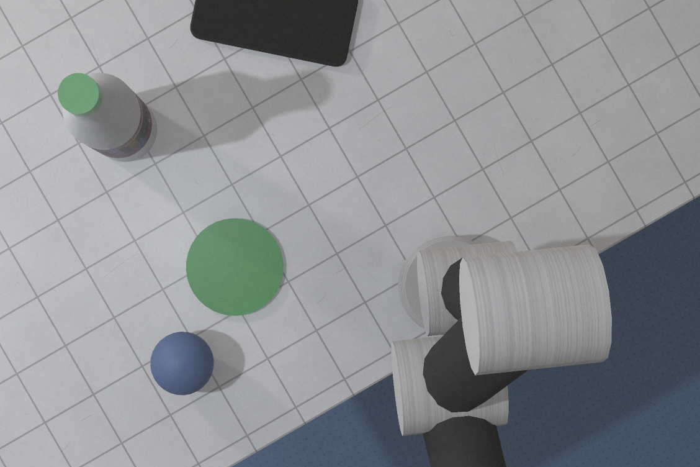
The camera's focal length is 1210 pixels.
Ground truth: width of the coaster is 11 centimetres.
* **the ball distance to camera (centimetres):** 131.2
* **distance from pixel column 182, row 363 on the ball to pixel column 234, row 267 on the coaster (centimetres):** 13.4
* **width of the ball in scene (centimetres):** 6.9
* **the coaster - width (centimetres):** 11
